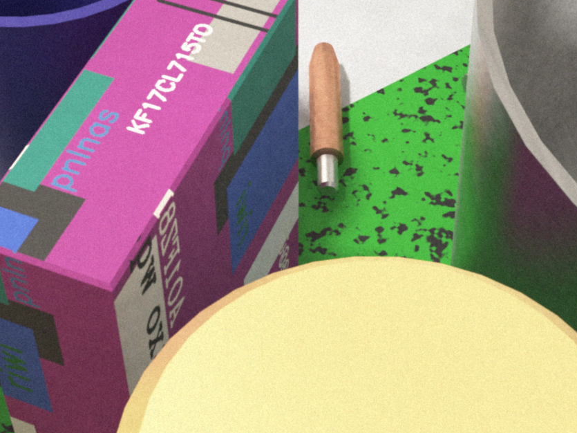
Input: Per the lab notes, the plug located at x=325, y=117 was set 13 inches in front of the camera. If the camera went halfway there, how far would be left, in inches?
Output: 6.5
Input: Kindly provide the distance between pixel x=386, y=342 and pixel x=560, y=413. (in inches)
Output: 0.9
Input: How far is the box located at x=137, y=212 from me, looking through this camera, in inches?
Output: 8.2
